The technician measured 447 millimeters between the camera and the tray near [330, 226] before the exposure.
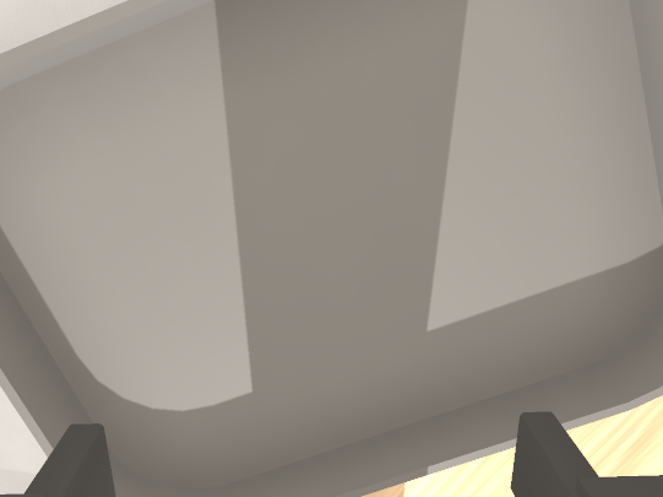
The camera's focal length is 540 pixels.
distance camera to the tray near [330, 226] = 447 millimeters
